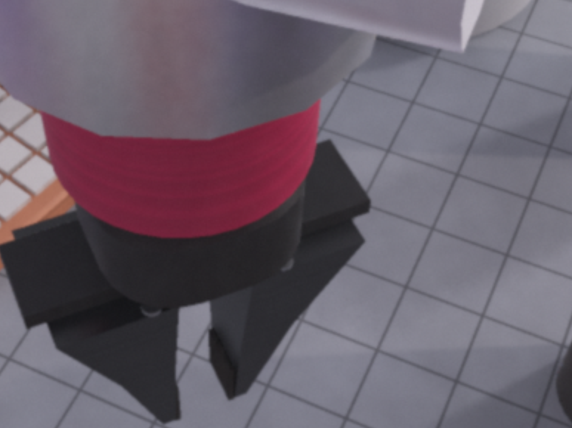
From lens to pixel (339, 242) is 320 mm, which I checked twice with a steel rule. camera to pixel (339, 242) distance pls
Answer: The depth is 320 mm.
